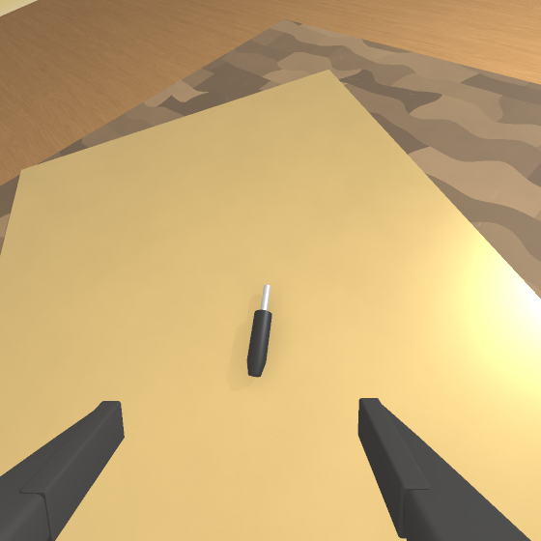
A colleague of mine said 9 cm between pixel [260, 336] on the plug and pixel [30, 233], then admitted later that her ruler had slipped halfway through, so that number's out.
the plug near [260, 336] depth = 16.2 cm.
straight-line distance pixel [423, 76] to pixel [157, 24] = 268.9 cm.
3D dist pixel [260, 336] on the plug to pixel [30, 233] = 21.6 cm.
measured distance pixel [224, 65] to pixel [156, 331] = 31.8 cm.
